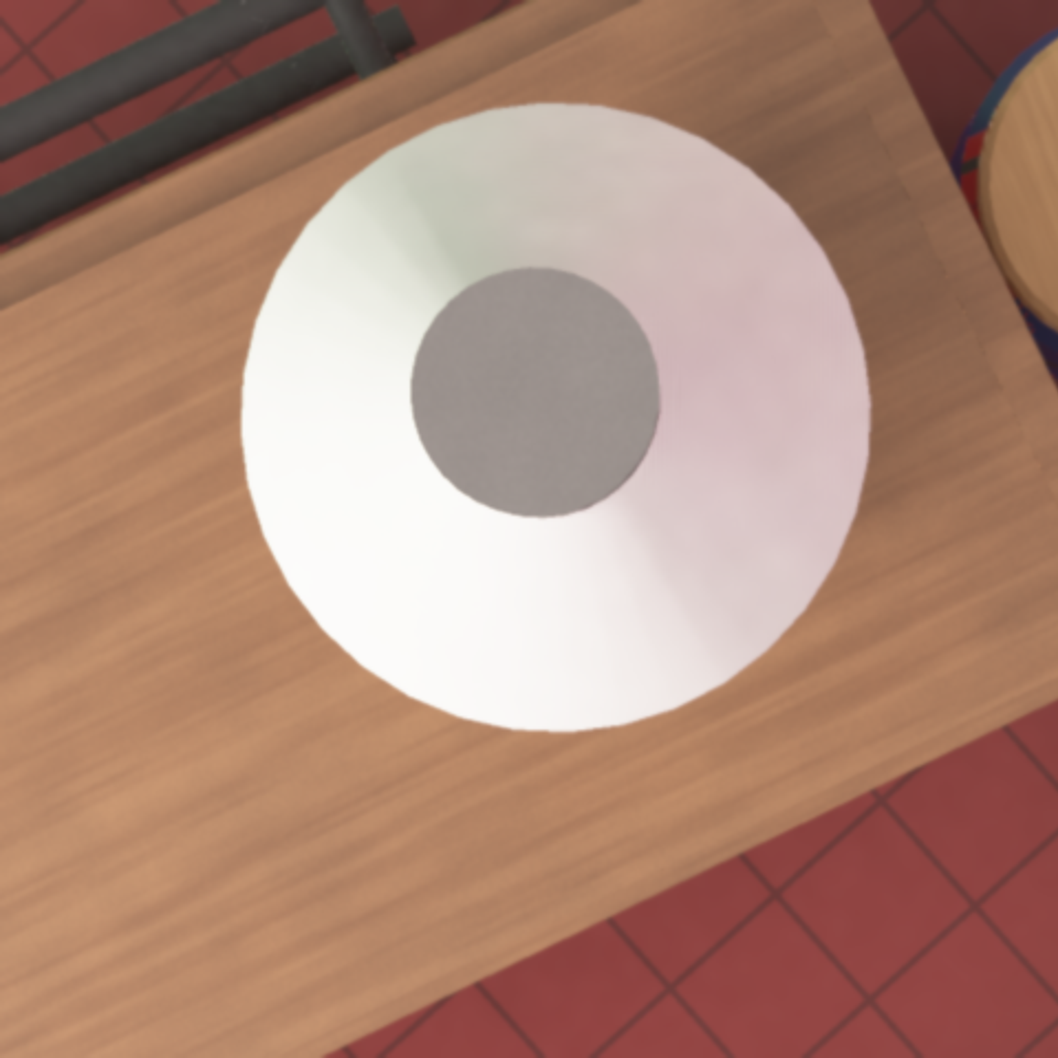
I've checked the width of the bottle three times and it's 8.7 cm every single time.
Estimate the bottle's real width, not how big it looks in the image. 8.7 cm
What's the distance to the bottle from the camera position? 46.5 cm
